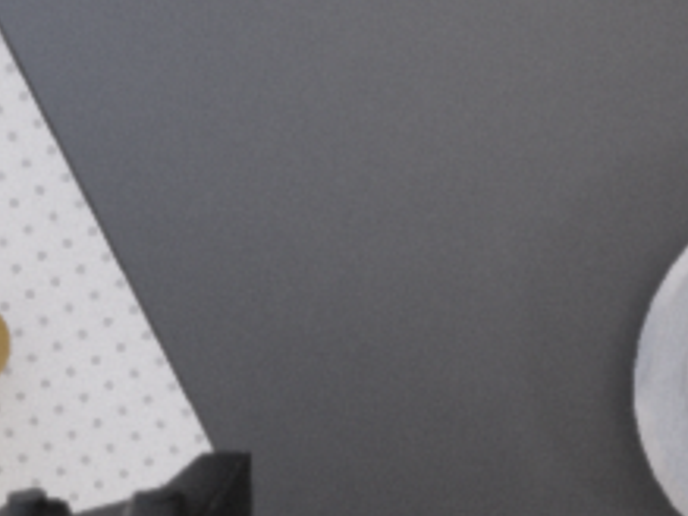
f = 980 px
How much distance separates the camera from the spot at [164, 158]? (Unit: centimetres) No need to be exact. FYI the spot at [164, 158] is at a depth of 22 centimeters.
22 centimeters

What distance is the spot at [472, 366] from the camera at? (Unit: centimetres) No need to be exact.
22 centimeters

